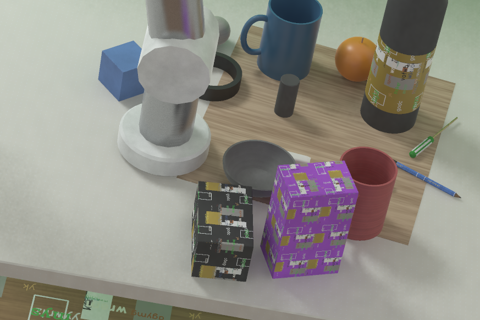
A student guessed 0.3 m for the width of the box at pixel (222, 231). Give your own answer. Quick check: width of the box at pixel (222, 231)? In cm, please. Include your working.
Distance from the camera ~ 280.4 cm
Edges: (192, 228), (253, 234)
Span in the image = sqrt((253 - 192)**2 + (234 - 228)**2) = 61 px
Focal length ~ 2030 px
True span = distance from the camera * span in the image / focal length = 280.4 * 61 / 2030 = 8.4 cm
